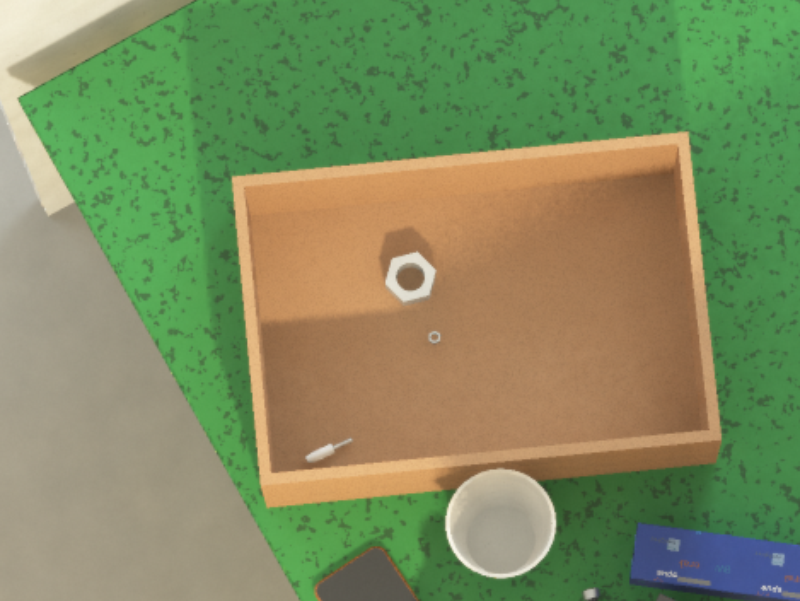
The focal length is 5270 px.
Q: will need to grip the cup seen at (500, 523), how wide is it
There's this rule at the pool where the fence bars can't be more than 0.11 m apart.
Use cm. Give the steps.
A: Depth ≈ 435.9 cm
Endpoints: (446, 524), (555, 524)
Apparent size = 555 − 446 = 109 px
True size = depth × apparent size / focal length = 435.9 × 109 / 5270 = 9.0 cm
